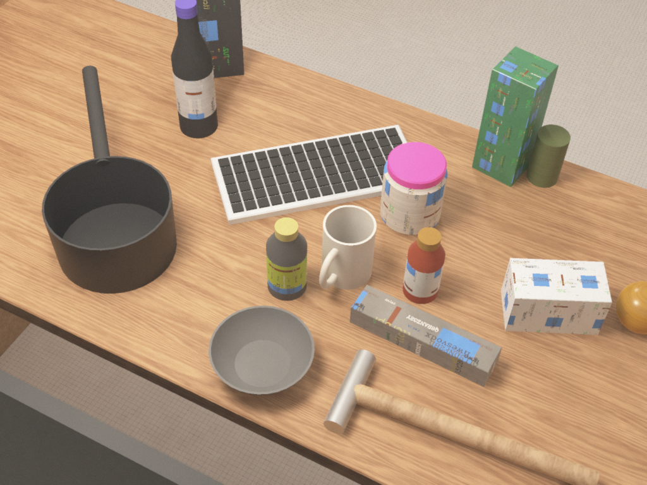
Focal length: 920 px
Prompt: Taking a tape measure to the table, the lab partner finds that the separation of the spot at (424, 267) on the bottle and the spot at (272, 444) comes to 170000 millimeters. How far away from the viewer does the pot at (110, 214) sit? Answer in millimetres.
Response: 1332 millimeters.

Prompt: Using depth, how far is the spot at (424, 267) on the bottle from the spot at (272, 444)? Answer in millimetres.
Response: That 170000 millimeters doesn't fit this picture. I'd estimate 885 millimeters.

